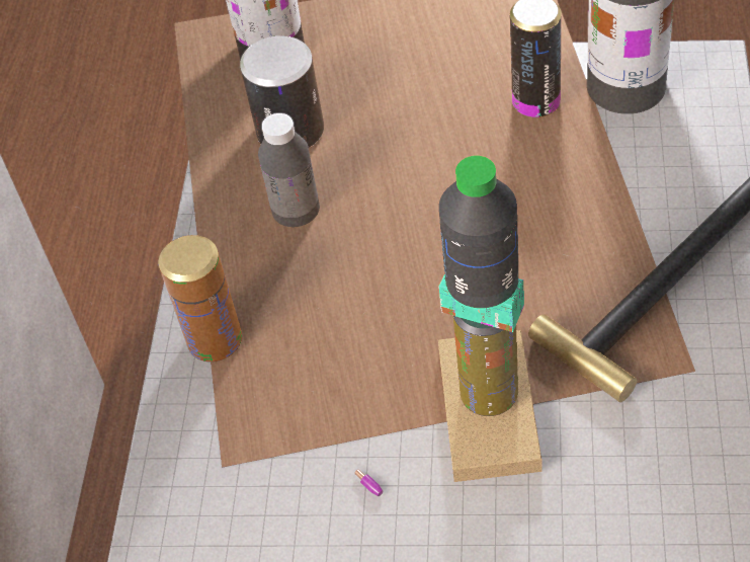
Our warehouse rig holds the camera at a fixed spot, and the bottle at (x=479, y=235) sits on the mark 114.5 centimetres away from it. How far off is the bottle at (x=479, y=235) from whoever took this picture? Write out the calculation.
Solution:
Distance = 114.5 cm, as given
Answer: 114.5 cm
